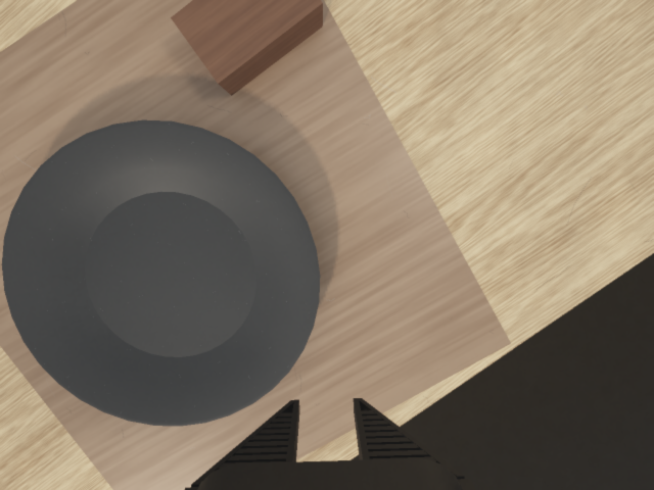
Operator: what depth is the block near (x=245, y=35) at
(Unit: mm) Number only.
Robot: 235
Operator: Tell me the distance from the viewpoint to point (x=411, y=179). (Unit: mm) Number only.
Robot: 288
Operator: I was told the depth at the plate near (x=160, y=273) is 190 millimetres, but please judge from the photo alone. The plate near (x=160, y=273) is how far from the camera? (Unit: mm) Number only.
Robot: 293
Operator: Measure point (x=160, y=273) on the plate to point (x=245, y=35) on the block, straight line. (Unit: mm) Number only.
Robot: 169
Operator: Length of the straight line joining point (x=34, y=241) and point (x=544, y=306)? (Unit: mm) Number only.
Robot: 365
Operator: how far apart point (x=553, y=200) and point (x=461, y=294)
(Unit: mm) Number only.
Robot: 93
